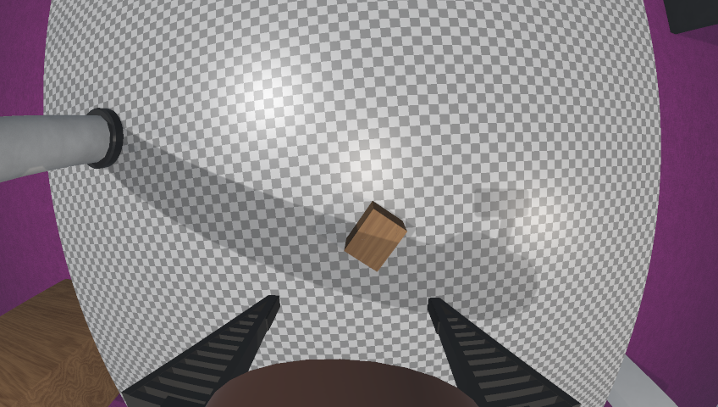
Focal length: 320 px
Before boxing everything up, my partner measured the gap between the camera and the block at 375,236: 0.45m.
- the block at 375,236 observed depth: 0.45m.
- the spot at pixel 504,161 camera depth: 0.485m.
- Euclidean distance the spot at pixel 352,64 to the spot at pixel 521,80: 0.278m.
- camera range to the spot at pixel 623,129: 0.464m.
